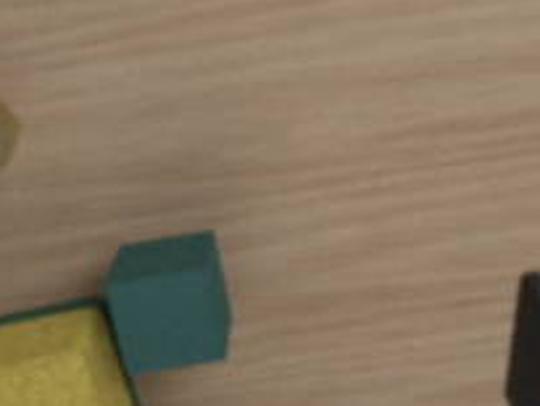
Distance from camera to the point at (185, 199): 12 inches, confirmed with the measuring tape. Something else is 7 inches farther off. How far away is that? 19 inches
